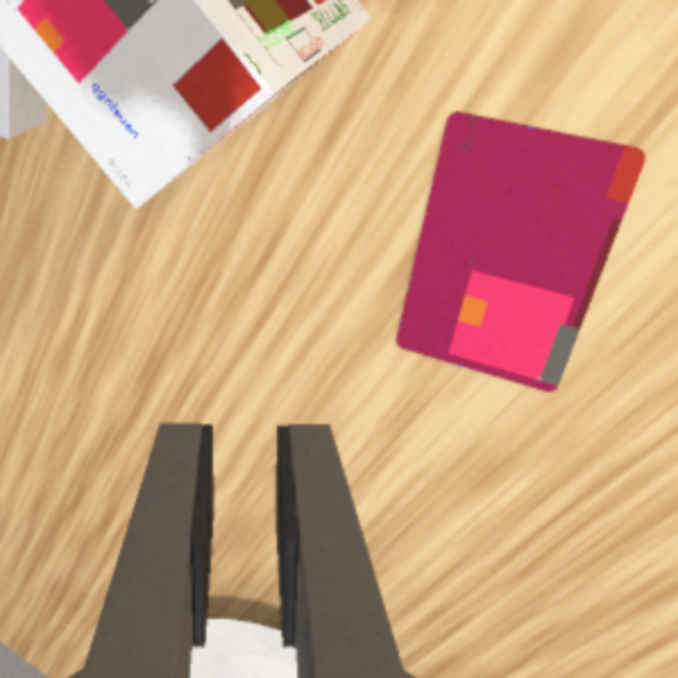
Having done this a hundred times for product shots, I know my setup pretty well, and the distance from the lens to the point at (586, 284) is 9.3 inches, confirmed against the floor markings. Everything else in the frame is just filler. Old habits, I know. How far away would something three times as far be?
27.9 inches
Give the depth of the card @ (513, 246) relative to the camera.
9.3 inches
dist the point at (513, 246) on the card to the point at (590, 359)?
1.8 inches
